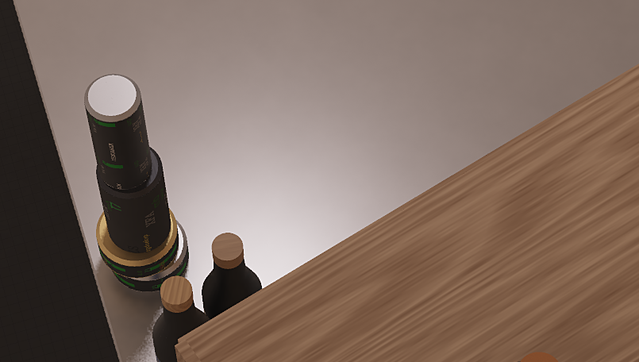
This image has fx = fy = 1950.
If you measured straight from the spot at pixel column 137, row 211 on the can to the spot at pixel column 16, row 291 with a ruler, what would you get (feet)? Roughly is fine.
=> About 4 feet, straight-line.
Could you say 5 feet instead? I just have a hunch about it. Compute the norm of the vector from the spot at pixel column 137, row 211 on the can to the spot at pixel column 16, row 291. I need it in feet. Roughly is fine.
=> Close to 4 feet.
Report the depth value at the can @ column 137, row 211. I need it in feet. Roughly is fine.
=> Depth: 6 feet.
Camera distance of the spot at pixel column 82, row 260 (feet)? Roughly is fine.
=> 10 feet or so.
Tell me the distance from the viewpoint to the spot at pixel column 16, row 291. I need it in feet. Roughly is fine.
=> Roughly 10 feet from the viewpoint.
